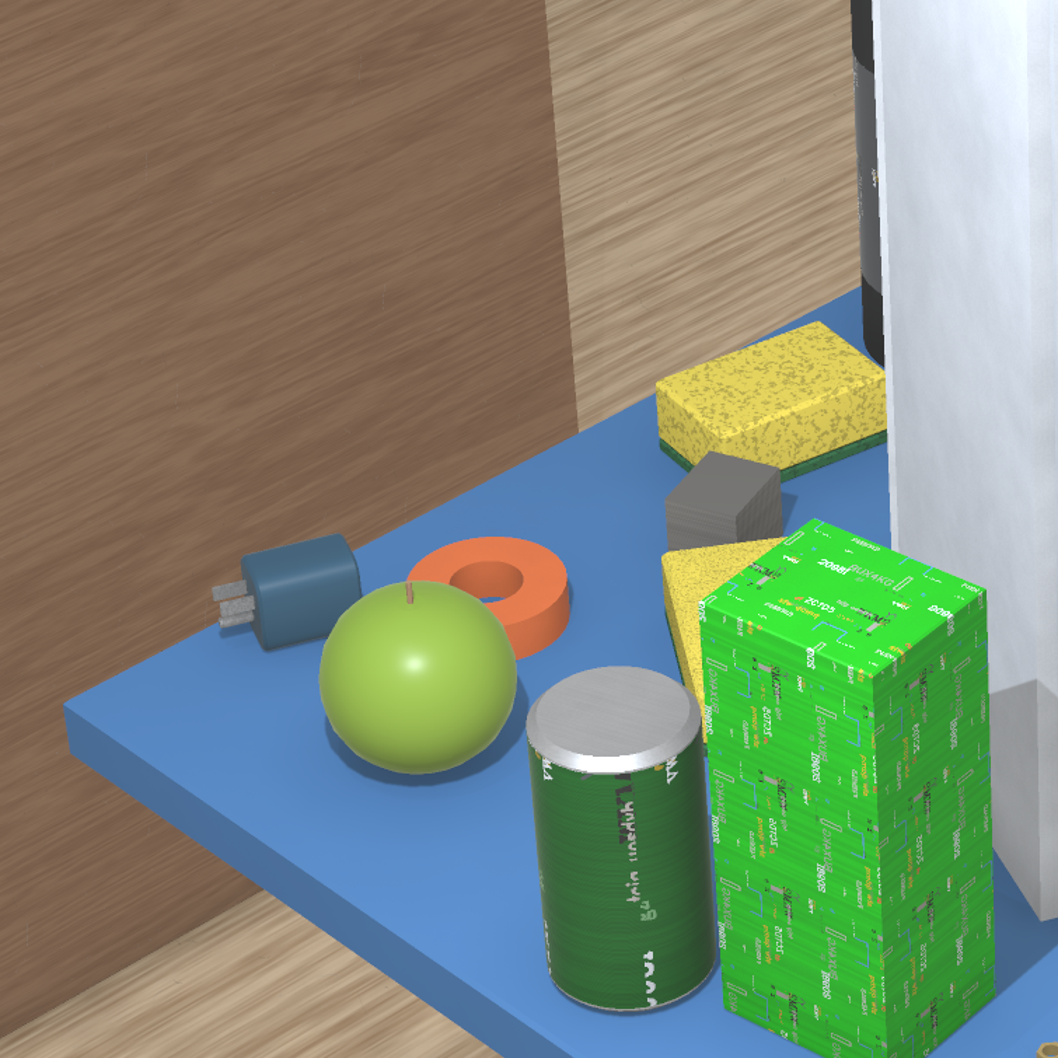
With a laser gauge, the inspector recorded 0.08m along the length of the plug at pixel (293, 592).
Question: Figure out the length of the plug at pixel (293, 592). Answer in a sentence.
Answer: The longest visible dimension of the plug at pixel (293, 592) is 0.08m.

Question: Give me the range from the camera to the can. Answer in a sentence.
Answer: Relative to the camera, the can sits at a depth of 2.34m.

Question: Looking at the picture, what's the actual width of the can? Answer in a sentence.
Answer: The can has a width of 0.09m.

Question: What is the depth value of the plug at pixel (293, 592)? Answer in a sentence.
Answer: The range from the camera to the plug at pixel (293, 592) is 2.67m.

